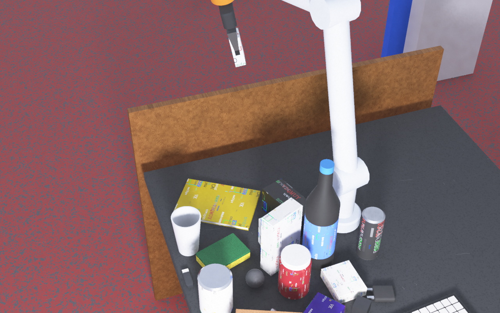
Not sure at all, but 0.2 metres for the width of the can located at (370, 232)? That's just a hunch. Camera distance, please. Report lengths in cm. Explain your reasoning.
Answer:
Actual span ~ 5.1 cm
Opposite edges: (359, 231), (381, 235)
Apparent span = sqrt((381 - 359)**2 + (235 - 231)**2) = 22 px
Focal length ~ 680 px
Distance from the camera = focal length * actual span / apparent span = 680 * 5.1 / 22 = 157.6 cm
